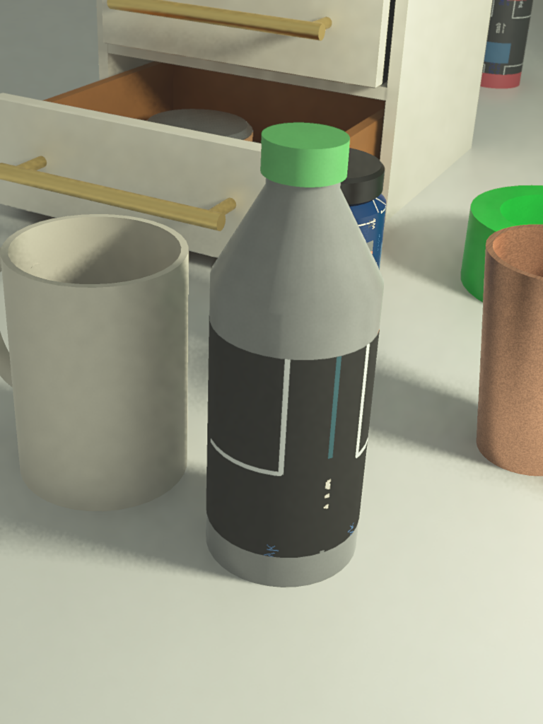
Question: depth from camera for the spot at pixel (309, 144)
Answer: Maybe 34 cm.

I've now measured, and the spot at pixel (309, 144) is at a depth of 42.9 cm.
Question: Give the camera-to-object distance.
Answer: 42.9 cm from the camera.

